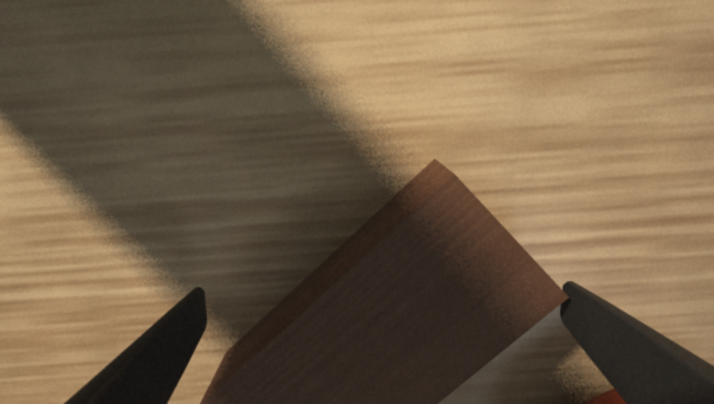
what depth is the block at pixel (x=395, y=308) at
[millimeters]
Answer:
124 mm
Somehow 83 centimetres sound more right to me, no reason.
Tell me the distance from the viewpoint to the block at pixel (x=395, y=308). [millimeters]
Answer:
124 mm
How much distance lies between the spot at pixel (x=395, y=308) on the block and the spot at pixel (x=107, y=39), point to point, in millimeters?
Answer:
118 mm
